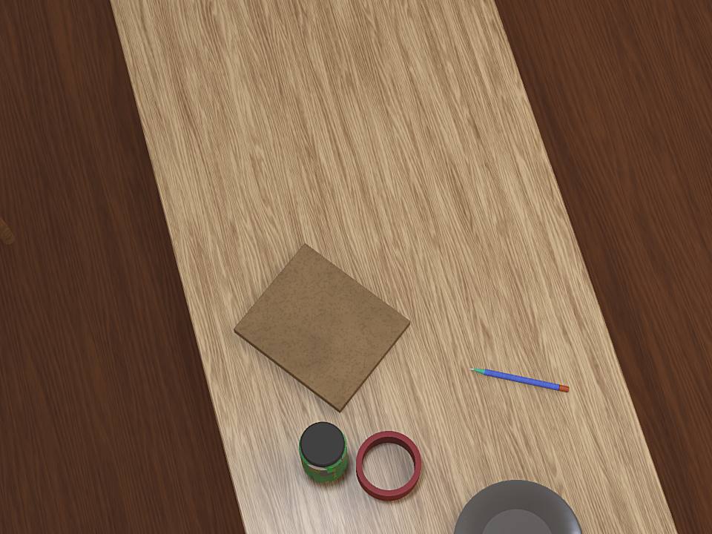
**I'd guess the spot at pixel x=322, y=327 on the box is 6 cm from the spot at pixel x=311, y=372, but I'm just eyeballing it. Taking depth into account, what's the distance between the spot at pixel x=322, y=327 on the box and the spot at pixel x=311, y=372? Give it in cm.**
About 7 cm.

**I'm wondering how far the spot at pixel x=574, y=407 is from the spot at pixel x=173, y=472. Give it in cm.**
About 116 cm.

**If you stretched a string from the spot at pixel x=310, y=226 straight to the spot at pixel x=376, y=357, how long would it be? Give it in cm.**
About 23 cm.

